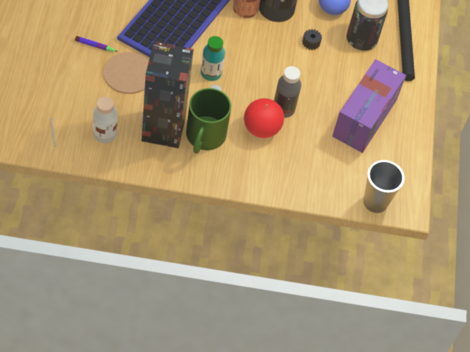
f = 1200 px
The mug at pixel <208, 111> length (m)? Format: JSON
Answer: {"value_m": 0.12}
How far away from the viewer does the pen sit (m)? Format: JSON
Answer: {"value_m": 2.35}
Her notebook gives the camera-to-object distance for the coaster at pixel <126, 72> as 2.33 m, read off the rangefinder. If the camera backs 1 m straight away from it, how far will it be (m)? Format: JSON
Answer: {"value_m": 3.33}
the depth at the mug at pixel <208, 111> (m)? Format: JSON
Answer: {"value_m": 2.28}
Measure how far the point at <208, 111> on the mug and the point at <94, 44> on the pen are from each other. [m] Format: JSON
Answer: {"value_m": 0.27}
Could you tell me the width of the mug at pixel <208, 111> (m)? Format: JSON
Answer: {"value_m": 0.07}
